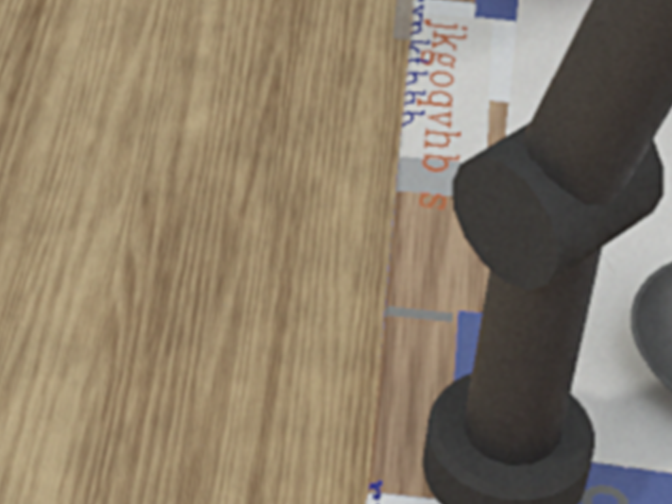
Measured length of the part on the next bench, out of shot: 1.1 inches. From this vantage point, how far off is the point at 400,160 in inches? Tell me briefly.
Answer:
Looks like 44 inches.
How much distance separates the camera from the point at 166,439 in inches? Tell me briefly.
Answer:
76.1 inches from the camera.
